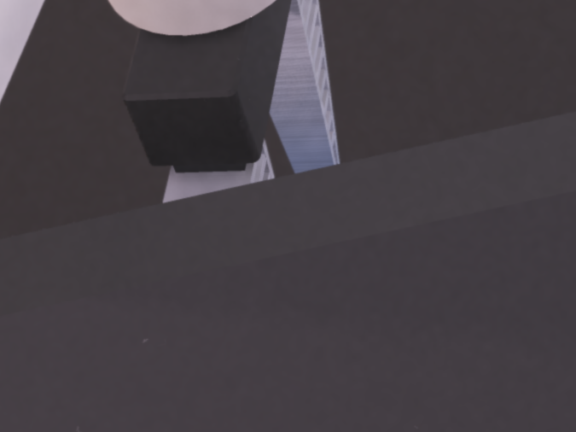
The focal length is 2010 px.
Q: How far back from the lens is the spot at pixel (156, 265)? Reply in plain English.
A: It's roughly 396 millimeters from the lens.
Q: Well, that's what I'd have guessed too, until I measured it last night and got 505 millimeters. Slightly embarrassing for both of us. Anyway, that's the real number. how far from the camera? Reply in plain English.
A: The depth is 505 millimeters.
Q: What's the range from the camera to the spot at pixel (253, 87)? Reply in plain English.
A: The depth is 747 millimeters.
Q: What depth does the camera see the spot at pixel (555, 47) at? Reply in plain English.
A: That's 2982 millimeters.
